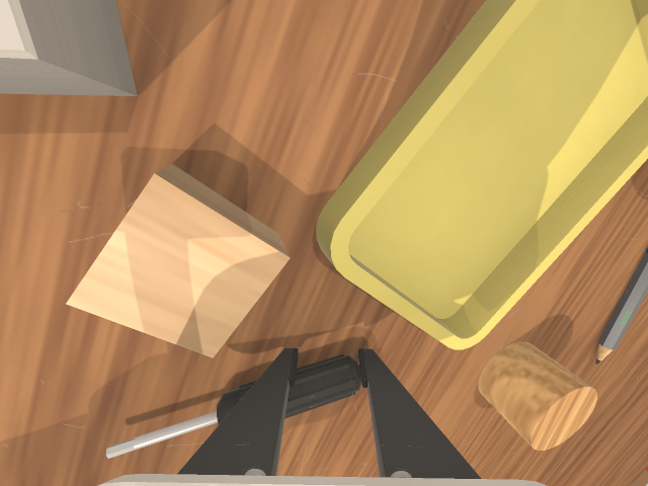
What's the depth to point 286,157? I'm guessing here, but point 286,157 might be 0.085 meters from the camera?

Roughly 0.101 meters.

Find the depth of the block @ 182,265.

Roughly 0.08 meters.

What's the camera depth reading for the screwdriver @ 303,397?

Roughly 0.122 meters.

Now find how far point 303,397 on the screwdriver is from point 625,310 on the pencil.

Roughly 0.234 meters.

